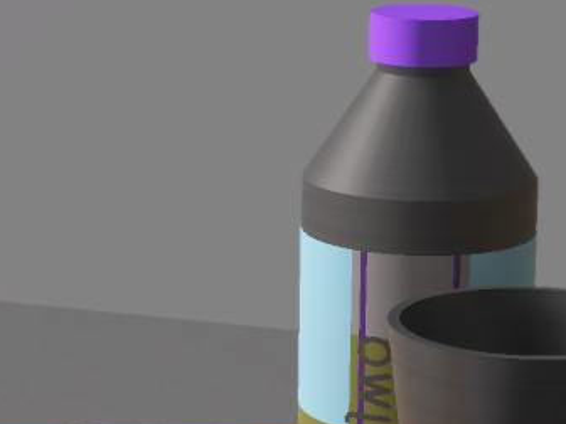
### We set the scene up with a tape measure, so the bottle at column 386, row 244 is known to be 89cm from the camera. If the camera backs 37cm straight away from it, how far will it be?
That comes to 126cm.

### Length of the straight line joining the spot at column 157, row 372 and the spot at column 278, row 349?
It comes to 37.1cm.

